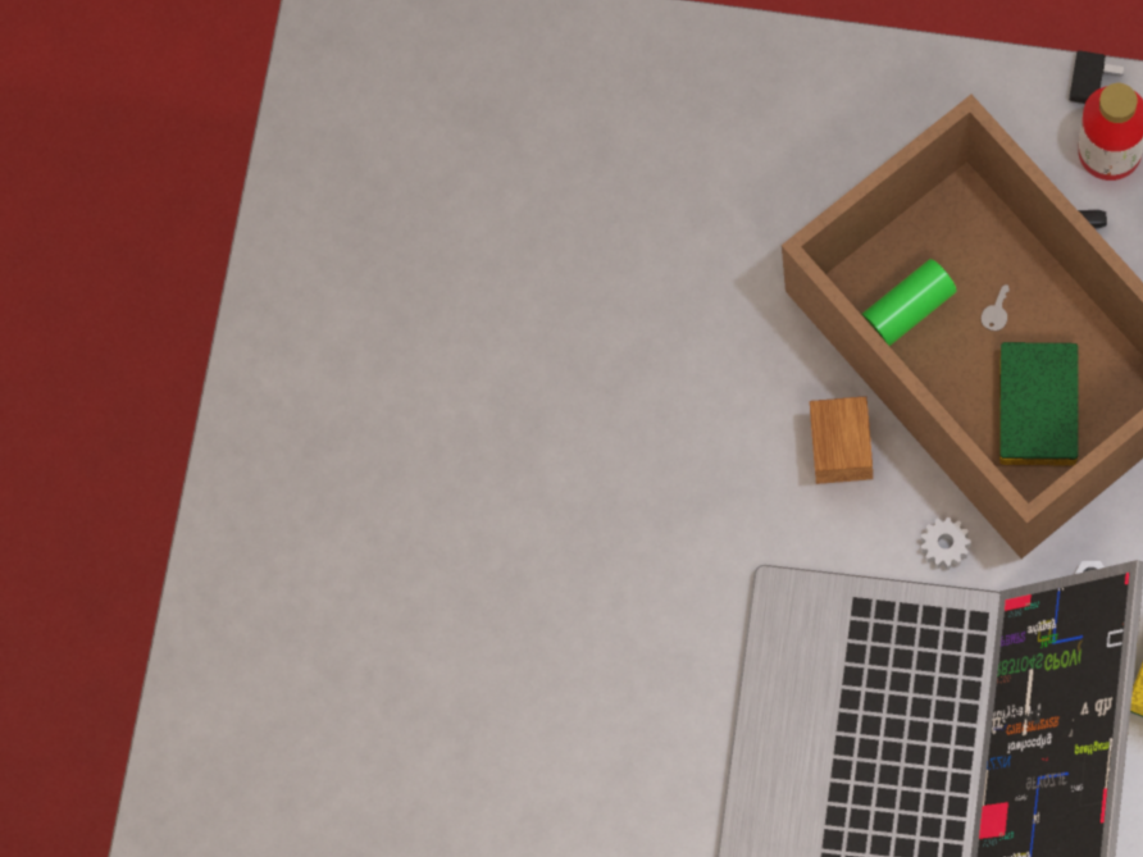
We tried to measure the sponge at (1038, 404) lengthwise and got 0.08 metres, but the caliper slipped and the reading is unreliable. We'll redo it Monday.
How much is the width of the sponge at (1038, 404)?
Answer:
about 0.06 metres
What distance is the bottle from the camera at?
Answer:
about 2.95 metres
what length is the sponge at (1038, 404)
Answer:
about 0.1 metres
